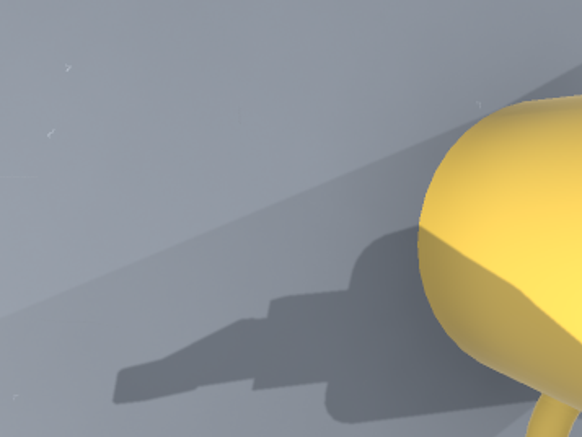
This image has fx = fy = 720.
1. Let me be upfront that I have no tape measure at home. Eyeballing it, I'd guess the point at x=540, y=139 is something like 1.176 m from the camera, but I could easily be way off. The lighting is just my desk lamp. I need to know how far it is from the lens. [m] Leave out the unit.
0.181
